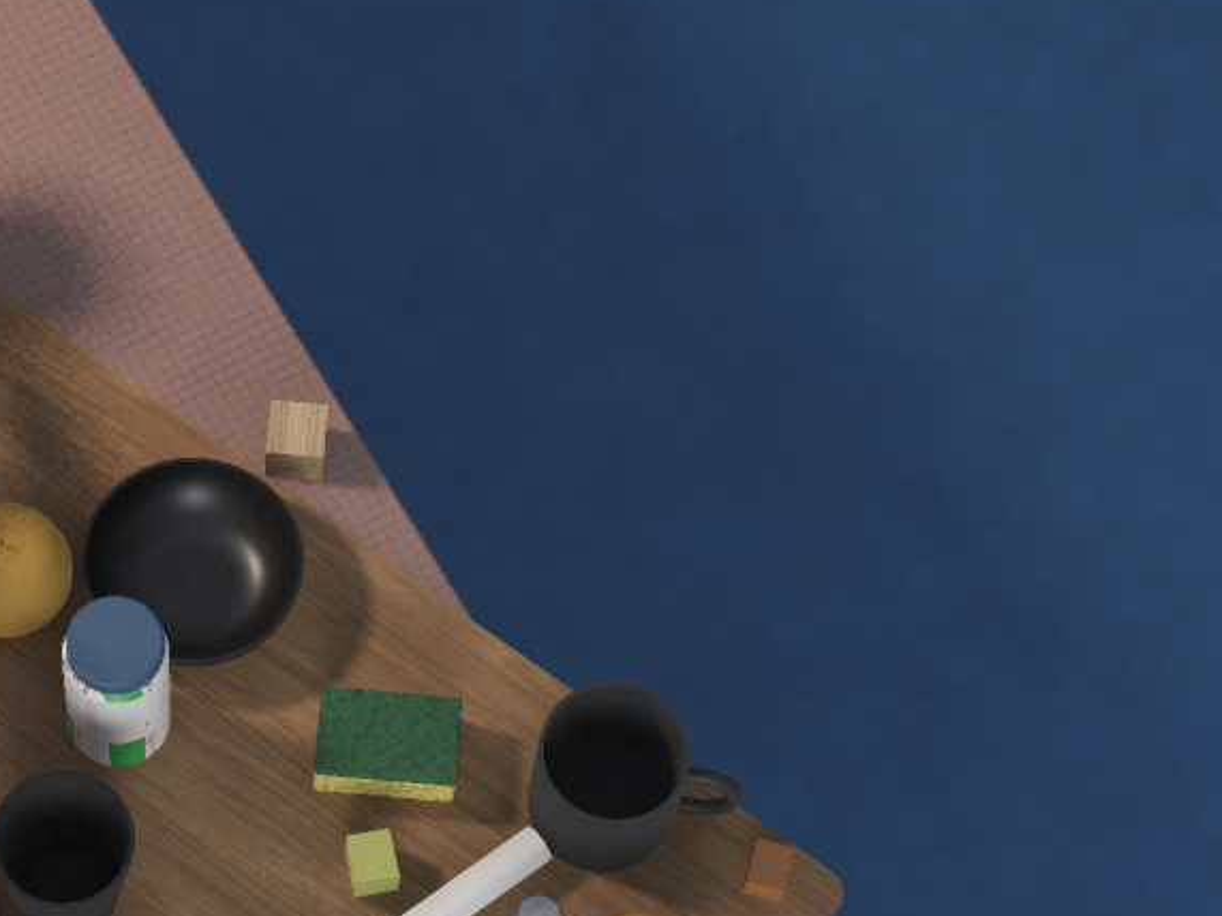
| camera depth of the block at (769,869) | 2.59m |
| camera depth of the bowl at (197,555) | 2.67m |
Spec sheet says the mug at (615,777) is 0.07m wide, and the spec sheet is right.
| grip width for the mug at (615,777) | 0.07m |
